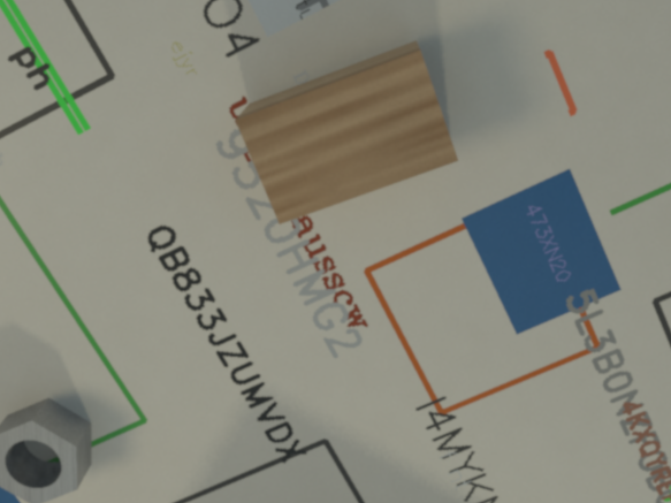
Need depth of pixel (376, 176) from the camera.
around 10.2 inches
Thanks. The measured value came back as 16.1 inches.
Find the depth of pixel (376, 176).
16.1 inches
